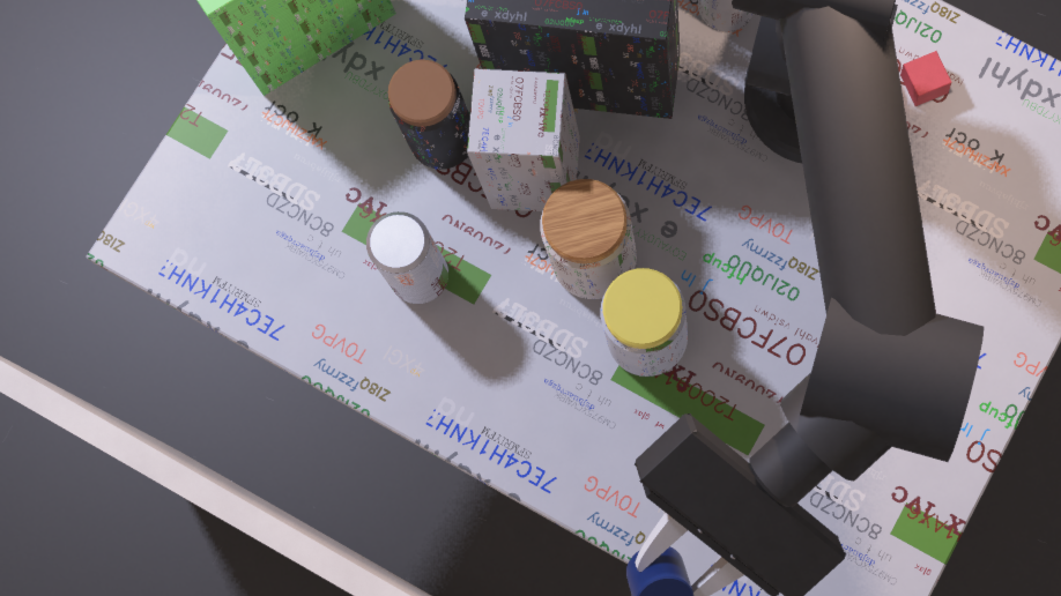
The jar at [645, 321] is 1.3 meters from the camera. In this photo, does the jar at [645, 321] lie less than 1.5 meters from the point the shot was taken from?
yes
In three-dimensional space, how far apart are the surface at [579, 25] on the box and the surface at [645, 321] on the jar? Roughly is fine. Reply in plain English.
I get 0.2 meters.
